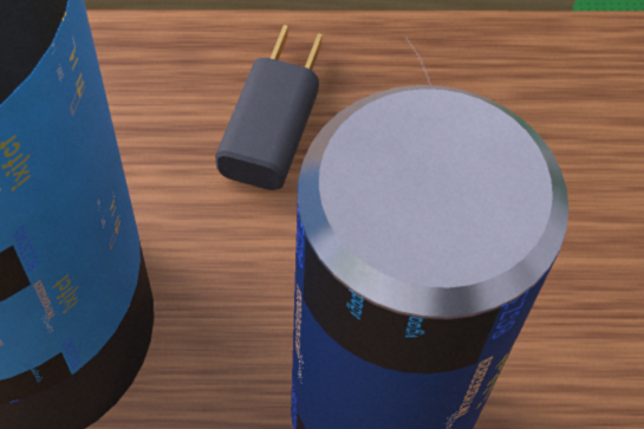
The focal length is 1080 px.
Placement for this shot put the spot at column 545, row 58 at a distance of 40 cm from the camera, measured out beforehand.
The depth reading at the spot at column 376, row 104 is 22.2 cm.
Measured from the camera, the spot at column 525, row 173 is 21.4 cm away.
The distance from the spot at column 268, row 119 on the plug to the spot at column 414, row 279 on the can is 17 cm.
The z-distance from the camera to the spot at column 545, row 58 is 40 cm.
